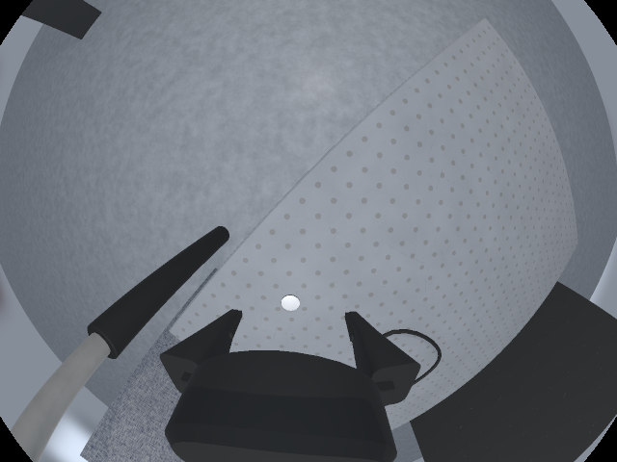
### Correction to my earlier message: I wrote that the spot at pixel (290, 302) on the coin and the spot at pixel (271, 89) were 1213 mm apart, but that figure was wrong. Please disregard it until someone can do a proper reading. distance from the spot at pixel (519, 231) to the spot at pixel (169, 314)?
about 1658 mm

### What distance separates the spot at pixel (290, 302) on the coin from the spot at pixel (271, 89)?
about 993 mm

